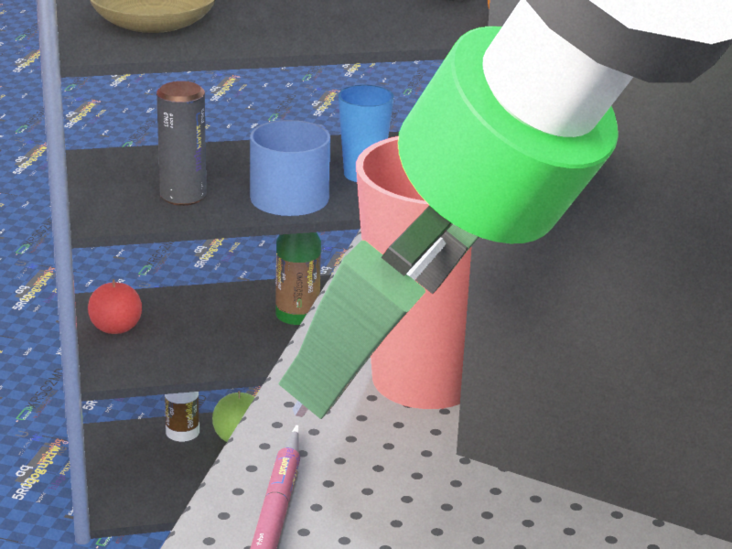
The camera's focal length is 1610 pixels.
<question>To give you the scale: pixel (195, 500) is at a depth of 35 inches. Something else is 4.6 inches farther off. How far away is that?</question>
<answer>39.6 inches</answer>
